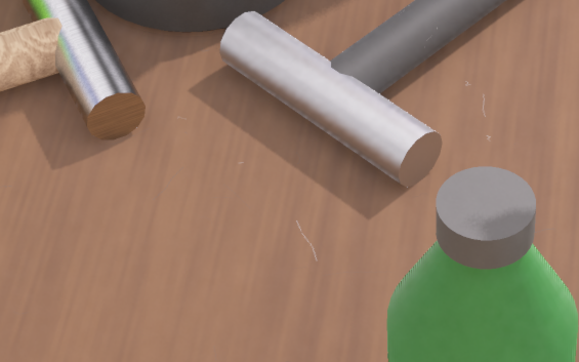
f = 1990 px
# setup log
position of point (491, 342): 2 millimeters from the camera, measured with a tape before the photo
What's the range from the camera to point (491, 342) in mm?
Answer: I think there's been a mix-up: it looks like 606 millimeters, not 2 millimeters.
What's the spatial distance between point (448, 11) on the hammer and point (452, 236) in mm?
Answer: 310 millimeters.
